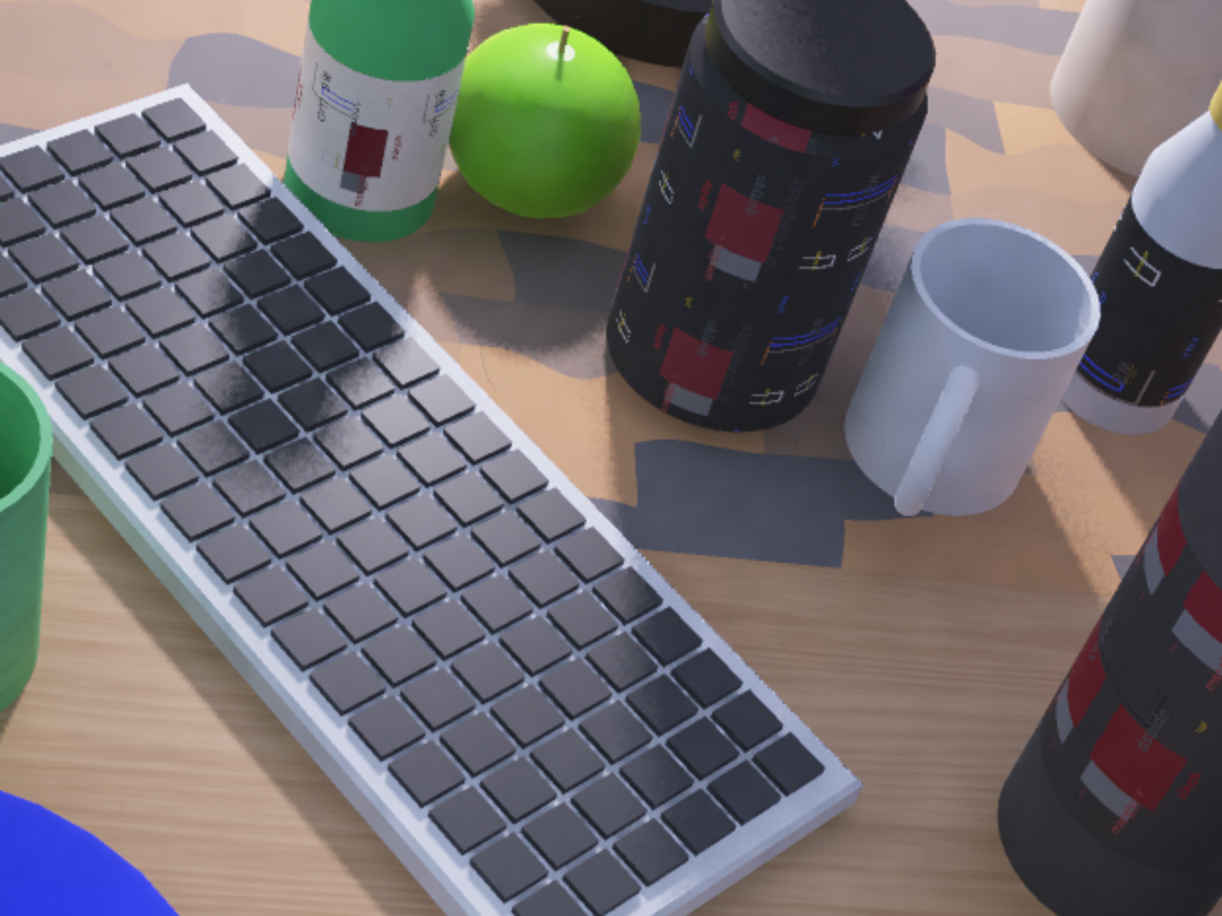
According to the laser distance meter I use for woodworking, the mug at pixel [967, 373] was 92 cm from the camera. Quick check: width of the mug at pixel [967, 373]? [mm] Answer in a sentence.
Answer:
Edge to edge, the mug at pixel [967, 373] spans 75mm.
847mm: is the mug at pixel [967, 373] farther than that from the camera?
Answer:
Yes.
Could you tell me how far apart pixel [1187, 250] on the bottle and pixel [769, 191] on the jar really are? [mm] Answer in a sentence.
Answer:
Pixel [1187, 250] on the bottle and pixel [769, 191] on the jar are 188mm apart.
